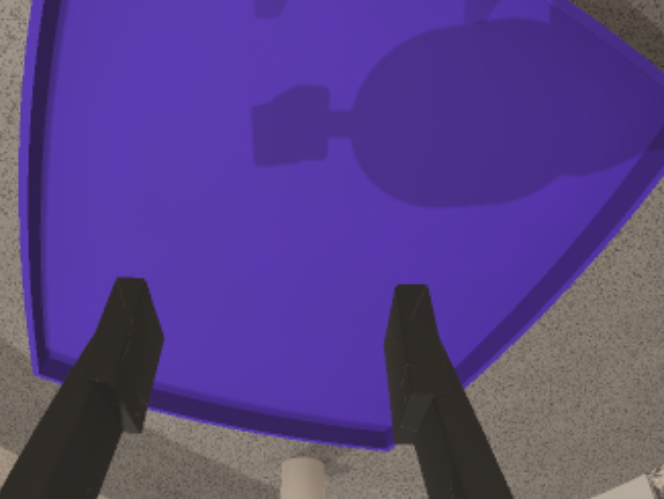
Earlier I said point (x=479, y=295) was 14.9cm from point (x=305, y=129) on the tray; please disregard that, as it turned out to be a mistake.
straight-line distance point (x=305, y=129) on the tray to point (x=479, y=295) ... 13.6cm
